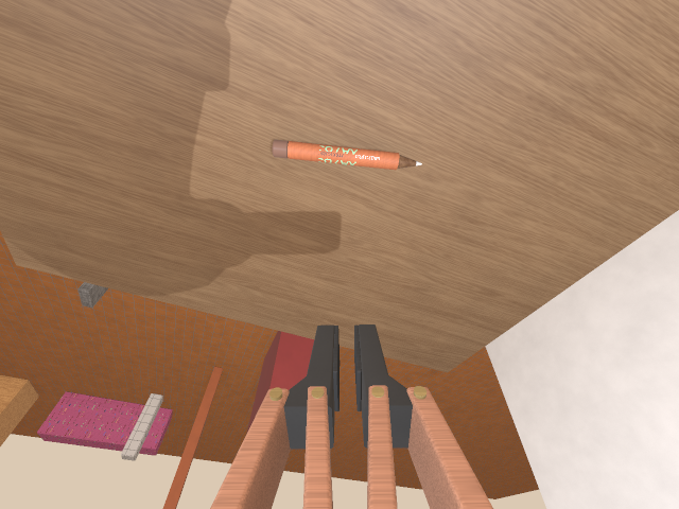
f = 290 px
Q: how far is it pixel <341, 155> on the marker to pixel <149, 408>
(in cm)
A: 276.8
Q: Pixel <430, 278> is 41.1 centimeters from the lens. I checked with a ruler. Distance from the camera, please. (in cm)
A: 41.1
